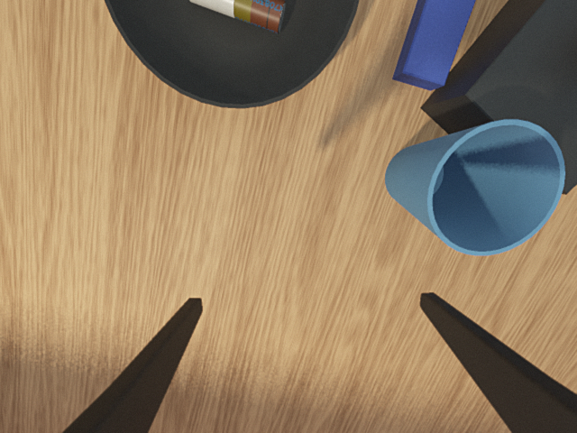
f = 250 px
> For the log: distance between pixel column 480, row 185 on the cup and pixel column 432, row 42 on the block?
4.7 inches
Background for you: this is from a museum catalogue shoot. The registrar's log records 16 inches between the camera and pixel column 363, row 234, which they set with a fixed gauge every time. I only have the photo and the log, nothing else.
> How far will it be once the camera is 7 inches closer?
9 inches
